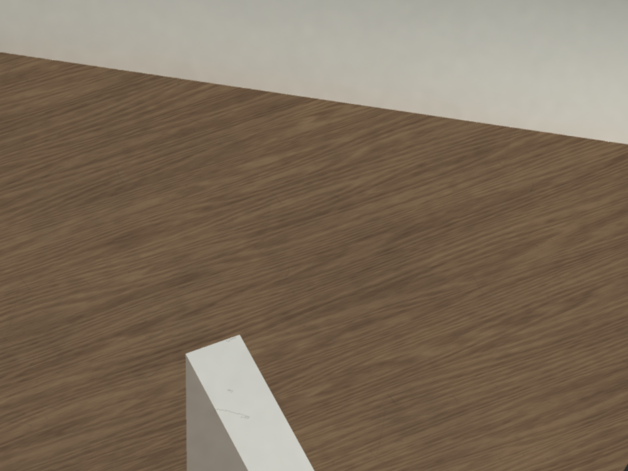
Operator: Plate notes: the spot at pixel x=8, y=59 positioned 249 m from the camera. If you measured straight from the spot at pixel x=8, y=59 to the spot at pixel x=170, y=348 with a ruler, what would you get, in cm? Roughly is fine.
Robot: 28 cm.
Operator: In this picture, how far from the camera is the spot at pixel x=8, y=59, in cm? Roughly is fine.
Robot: It looks closer to 249 cm, so I'd double-check that 249 m.
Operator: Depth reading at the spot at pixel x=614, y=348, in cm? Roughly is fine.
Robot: 234 cm.
